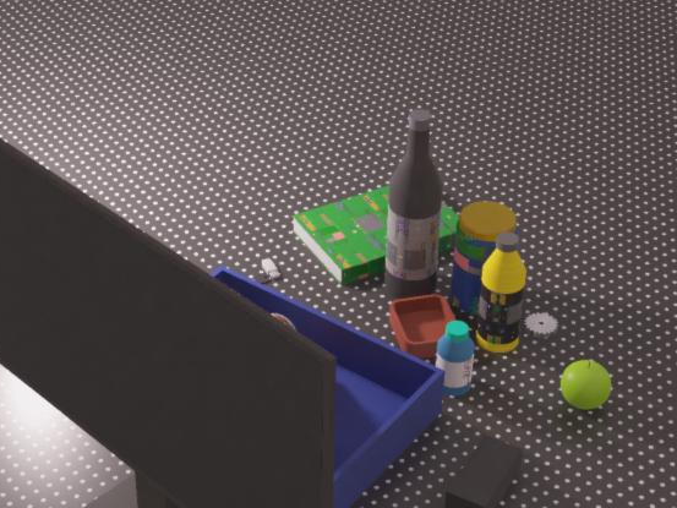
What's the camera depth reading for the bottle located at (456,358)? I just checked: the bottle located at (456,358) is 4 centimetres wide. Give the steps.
Physical size = 4.0 cm, as given
Edges: (436, 358), (473, 358)
Size in the image = 473 - 436 = 37 px
Focal length ≈ 1570 px
Distance from the camera = focal length * physical size / size in the image = 1570 * 4.0 / 37 = 169.7 cm
